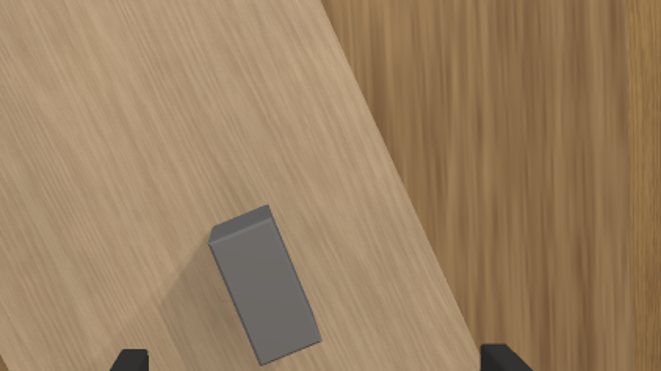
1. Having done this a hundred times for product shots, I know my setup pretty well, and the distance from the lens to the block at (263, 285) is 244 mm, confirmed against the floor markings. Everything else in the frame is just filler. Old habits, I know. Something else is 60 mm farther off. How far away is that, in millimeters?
304 mm.
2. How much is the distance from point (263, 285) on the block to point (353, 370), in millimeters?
79 mm.
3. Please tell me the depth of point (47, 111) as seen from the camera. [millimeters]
260 mm.
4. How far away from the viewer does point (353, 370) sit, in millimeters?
294 mm.
